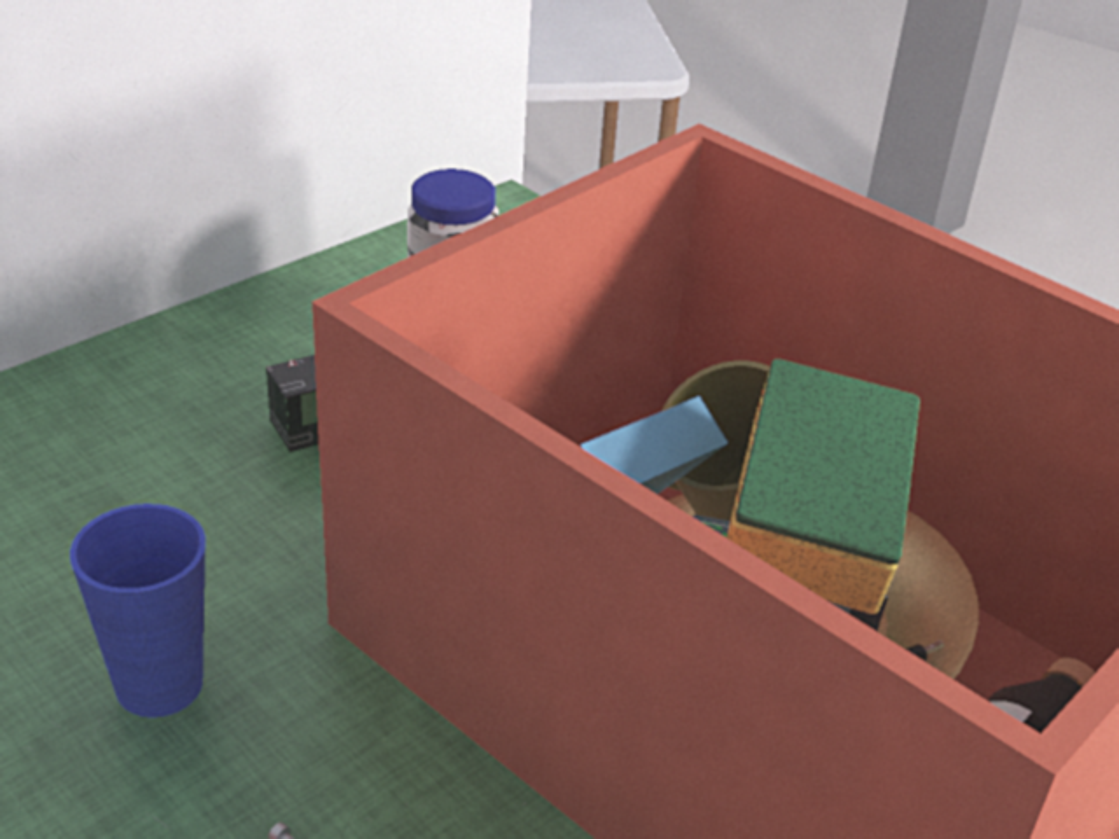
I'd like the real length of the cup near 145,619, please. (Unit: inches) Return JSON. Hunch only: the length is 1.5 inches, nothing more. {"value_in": 4.4}
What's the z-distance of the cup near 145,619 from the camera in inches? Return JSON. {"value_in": 28.9}
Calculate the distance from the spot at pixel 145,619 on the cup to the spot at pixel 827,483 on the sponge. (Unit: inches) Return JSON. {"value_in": 13.4}
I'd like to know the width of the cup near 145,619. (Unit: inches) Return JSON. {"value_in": 2.3}
